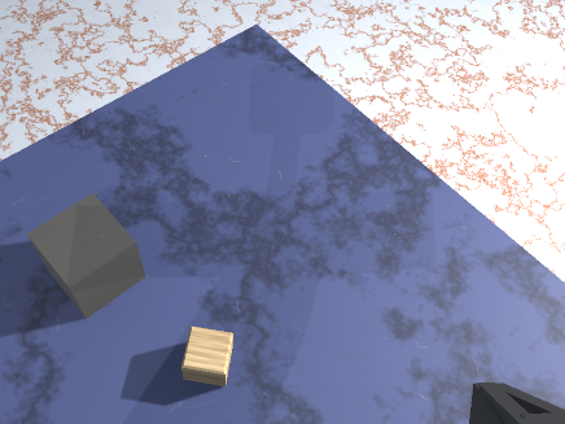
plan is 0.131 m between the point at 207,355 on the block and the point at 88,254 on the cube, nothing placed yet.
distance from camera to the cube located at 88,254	0.36 m
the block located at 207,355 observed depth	0.354 m
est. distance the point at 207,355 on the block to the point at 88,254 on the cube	0.1 m
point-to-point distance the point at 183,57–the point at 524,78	0.854 m
